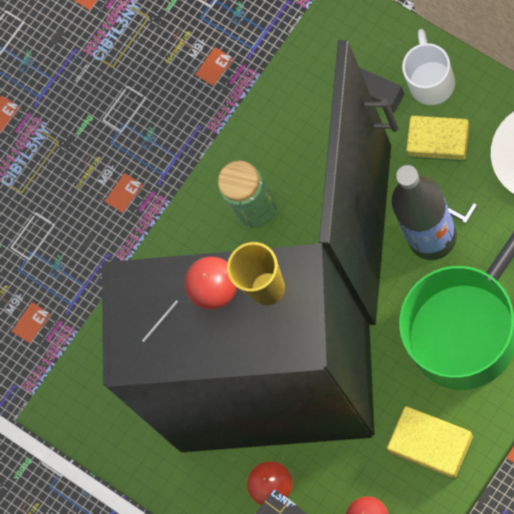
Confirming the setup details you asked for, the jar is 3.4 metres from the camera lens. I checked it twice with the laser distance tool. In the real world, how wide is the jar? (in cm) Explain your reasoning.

Distance from the camera ≈ 340.0 cm, as given
Endpoints: (229, 205), (265, 183)
Size in the image = √((265 - 229)² + (205 - 183)²) = 42 px
Focal length ≈ 2270 px
Actual size = distance from the camera × size in the image / focal length = 340.0 × 42 / 2270 = 6.3 cm
